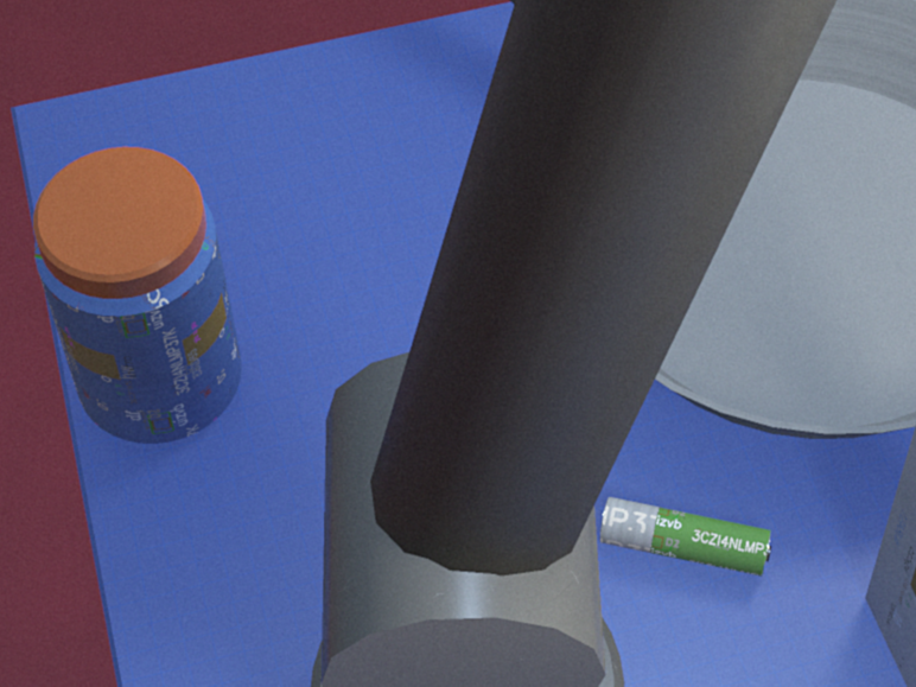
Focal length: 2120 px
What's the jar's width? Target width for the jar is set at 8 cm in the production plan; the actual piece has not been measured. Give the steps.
Depth ≈ 80.0 cm
Endpoints: (53, 316), (223, 273)
Size in the image = √((223 - 53)² + (316 - 273)²) = 175 px
Actual size = depth · size in the image / focal length = 80.0 · 175 / 2120 = 6.6 cm
